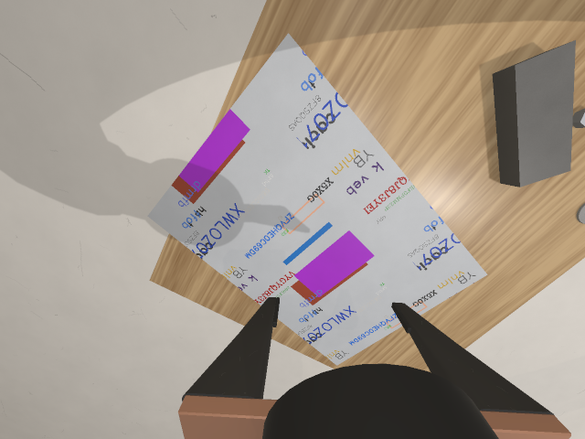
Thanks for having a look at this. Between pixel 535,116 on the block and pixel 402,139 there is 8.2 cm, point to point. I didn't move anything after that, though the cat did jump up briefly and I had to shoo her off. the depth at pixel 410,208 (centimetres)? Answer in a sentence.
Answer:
The depth is 18.3 cm.
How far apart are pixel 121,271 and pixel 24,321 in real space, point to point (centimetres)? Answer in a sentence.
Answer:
I get 16.9 cm.
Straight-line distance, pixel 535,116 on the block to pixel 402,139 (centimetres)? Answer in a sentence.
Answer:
It's 8.2 cm, as stated.
